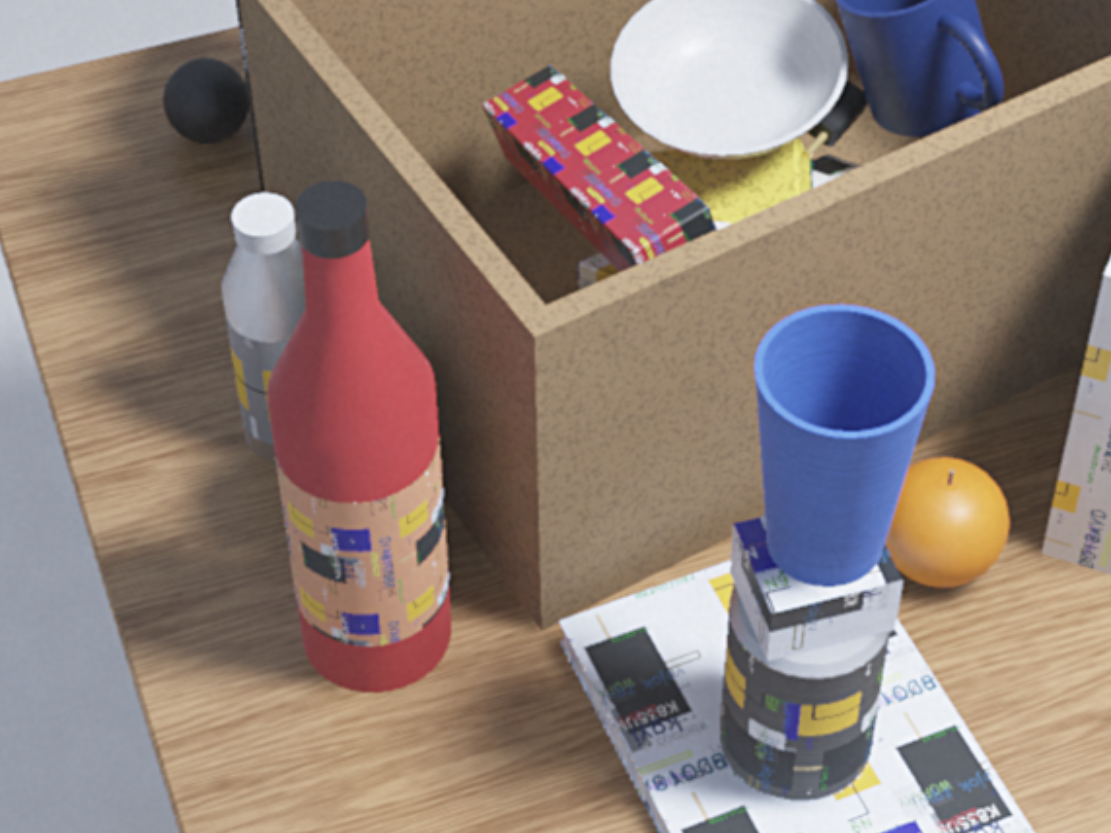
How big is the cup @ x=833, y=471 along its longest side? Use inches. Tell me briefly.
4.9 in, roughly.
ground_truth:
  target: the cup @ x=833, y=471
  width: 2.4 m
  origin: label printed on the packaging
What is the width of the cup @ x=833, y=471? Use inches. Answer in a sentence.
2.4 m can't be right. It looks like about 2.4 in.
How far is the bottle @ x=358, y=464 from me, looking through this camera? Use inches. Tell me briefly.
Close to 42.9 in.
